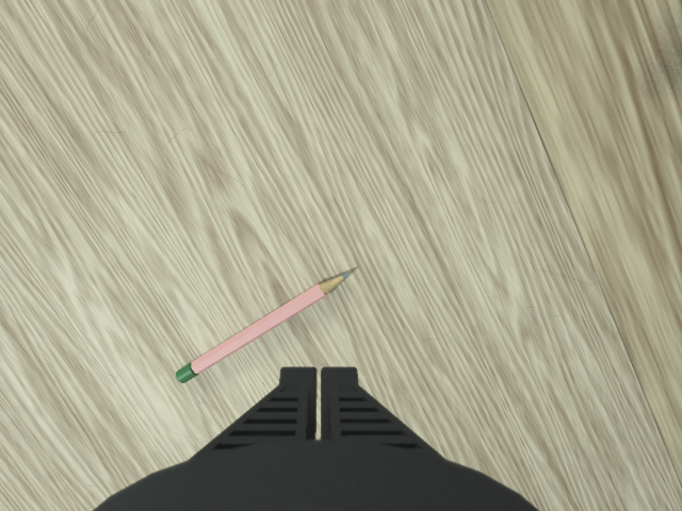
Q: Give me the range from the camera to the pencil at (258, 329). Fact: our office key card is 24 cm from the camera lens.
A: I'd estimate 26.7 cm.
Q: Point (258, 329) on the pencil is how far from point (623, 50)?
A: I'd say 21.2 cm.
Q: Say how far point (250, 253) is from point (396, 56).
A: It's about 11.6 cm.
